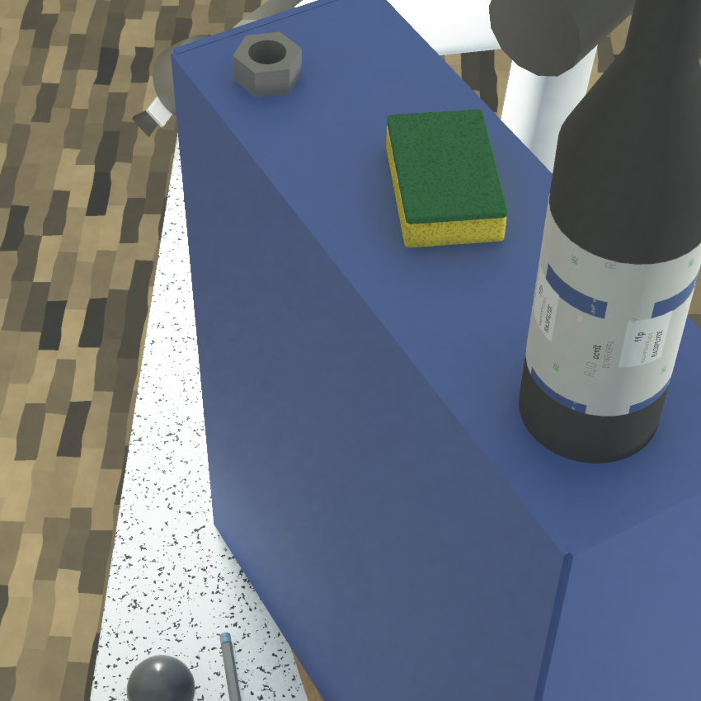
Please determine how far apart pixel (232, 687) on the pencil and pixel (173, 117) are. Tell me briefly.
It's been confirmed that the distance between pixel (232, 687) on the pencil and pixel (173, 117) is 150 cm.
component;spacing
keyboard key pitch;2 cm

Based on your figure, 150 cm.

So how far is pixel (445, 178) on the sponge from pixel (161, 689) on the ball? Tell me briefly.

41.1 cm

